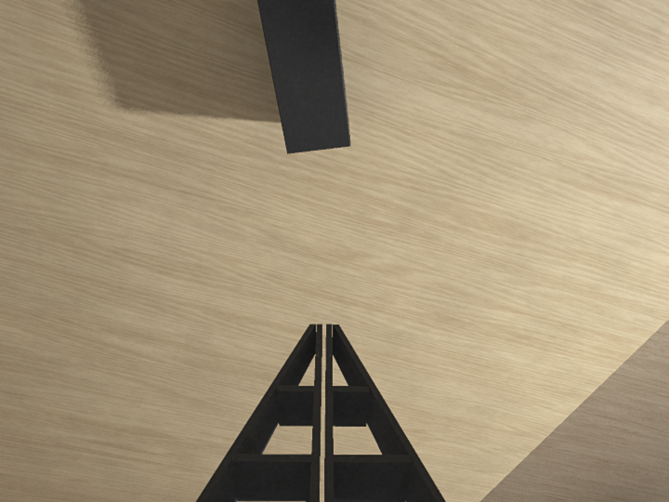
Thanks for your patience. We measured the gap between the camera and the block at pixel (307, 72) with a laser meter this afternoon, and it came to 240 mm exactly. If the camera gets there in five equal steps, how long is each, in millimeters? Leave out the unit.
48
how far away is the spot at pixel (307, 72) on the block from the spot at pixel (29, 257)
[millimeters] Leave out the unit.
279
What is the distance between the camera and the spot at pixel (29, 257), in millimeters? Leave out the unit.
368
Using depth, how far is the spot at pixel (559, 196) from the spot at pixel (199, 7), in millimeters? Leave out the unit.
272
